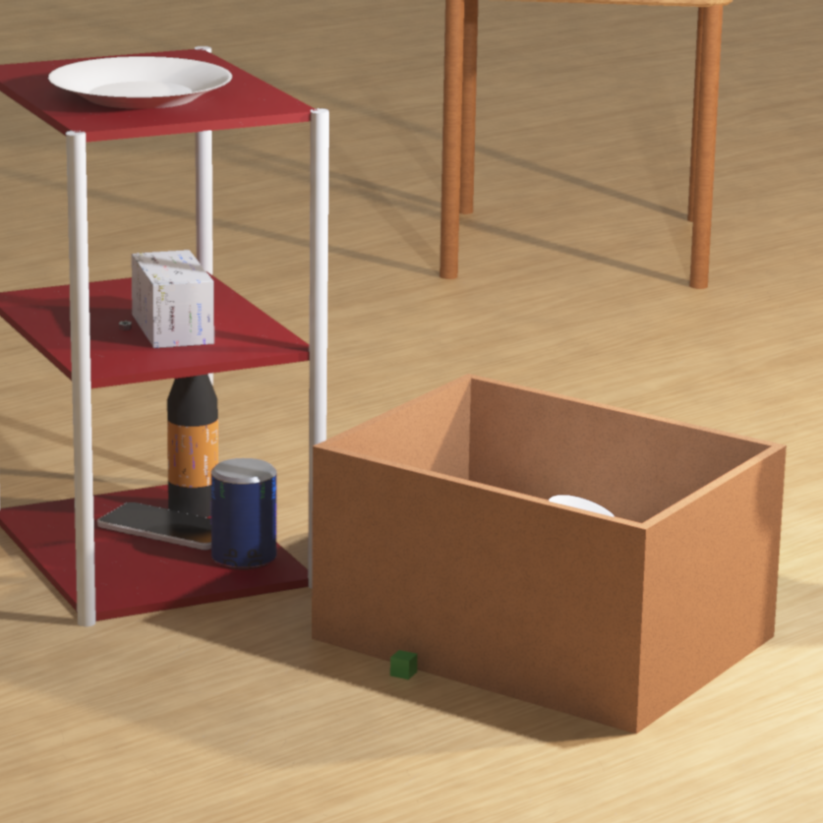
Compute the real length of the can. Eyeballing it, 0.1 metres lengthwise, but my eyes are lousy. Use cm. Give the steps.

Depth ≈ 322.1 cm
Endpoints: (243, 458), (243, 568)
Apparent span = 568 - 458 = 110 px
Focal length ≈ 2860 px
Physical span = depth * apparent span / focal length = 322.1 * 110 / 2860 = 12.4 cm
